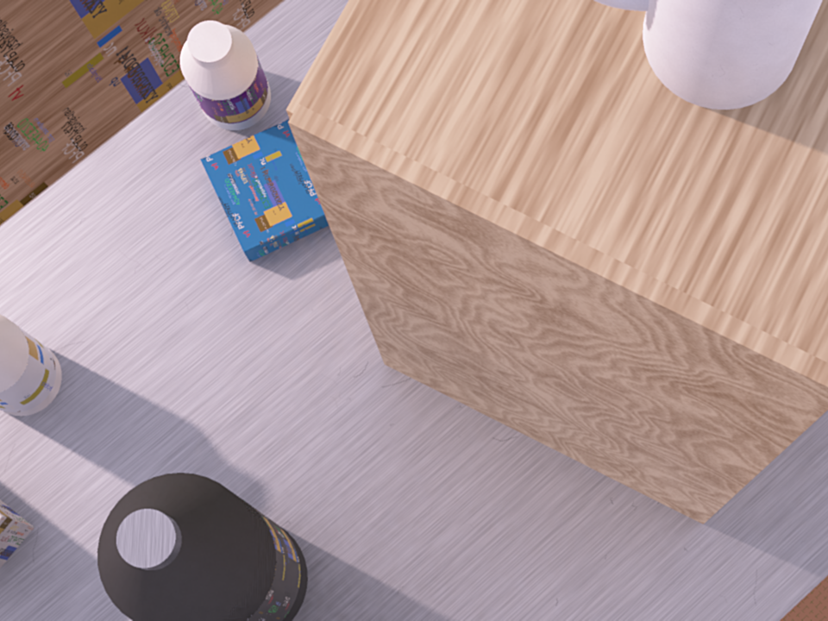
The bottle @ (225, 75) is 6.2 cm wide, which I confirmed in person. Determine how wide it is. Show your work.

Actual span = 6.2 cm (from the question)
Answer: 6.2 cm
